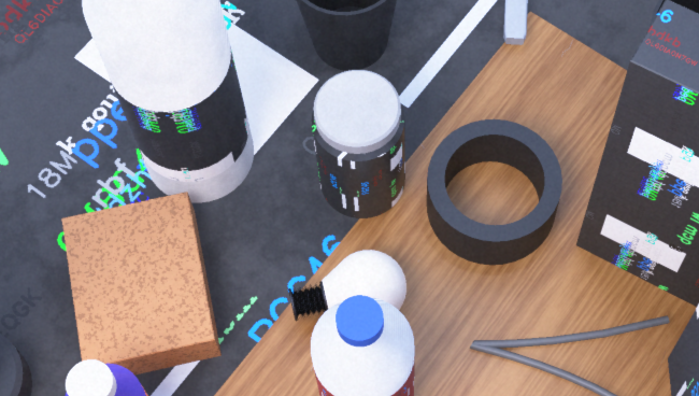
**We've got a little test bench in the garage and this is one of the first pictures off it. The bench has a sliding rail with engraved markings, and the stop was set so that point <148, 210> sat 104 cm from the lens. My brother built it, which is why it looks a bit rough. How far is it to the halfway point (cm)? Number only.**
52

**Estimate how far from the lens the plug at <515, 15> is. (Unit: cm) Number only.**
112.6

